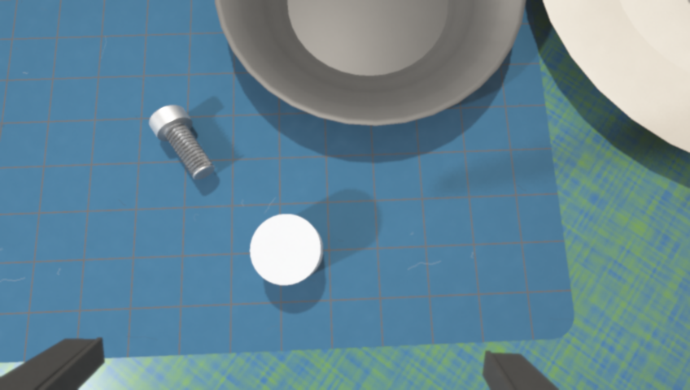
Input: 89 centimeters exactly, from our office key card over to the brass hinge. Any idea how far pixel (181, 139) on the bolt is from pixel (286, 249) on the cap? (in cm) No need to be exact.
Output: 8
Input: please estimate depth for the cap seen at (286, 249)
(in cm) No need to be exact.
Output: 16
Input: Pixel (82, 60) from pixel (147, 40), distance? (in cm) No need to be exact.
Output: 4
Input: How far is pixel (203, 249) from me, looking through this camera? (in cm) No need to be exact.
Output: 18
